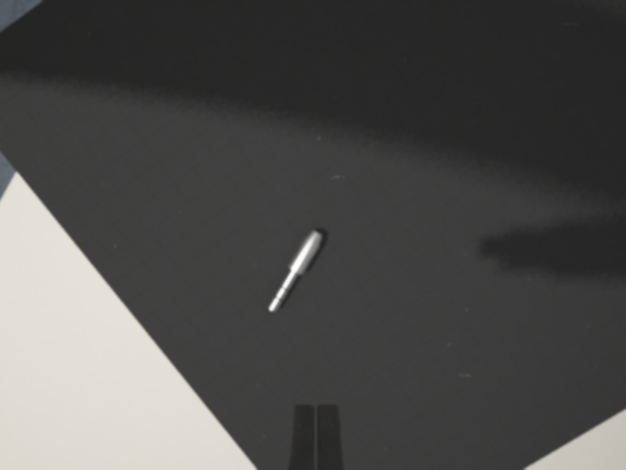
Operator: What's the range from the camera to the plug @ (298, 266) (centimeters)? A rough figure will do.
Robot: around 27 cm
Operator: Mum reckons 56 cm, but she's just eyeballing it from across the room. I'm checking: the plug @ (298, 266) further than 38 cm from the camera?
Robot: no
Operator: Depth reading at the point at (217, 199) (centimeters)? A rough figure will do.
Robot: around 27 cm
